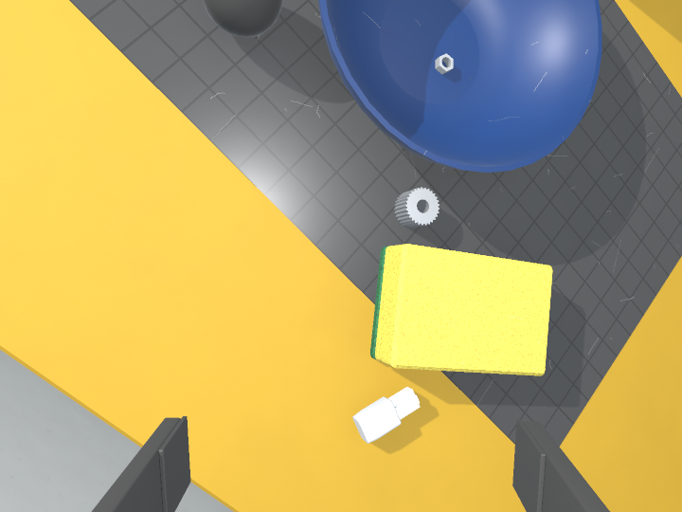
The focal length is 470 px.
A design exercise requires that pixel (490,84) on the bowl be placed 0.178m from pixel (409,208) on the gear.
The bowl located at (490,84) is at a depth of 0.296m.
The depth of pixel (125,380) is 0.227m.
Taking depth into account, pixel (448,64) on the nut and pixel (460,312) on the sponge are 0.151m apart.
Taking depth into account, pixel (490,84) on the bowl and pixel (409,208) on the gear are 0.104m apart.
